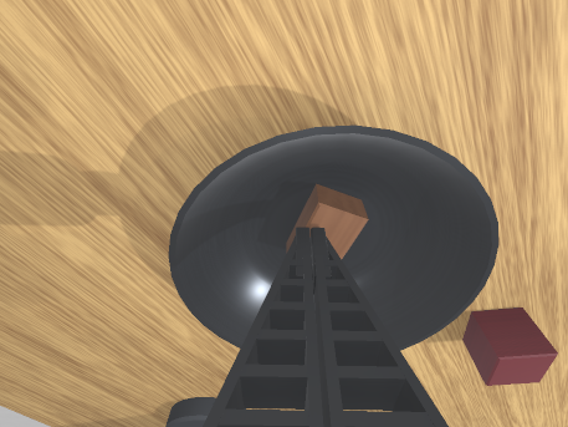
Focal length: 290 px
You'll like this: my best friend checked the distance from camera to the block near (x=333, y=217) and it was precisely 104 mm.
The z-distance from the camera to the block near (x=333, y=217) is 104 mm.
